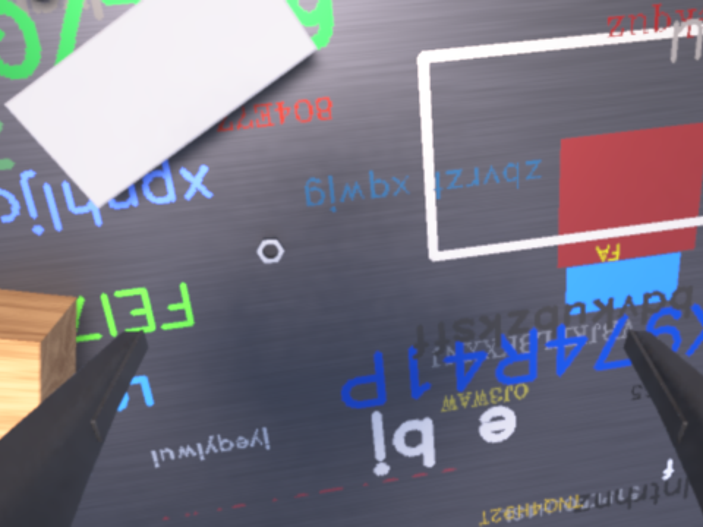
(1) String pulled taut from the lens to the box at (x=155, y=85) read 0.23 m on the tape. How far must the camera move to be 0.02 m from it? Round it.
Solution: 0.21 m
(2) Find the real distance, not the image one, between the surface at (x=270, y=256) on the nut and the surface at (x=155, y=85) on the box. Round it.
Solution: approx. 0.09 m
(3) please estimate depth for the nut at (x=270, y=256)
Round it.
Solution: approx. 0.28 m
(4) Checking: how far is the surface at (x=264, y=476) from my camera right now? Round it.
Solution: approx. 0.33 m
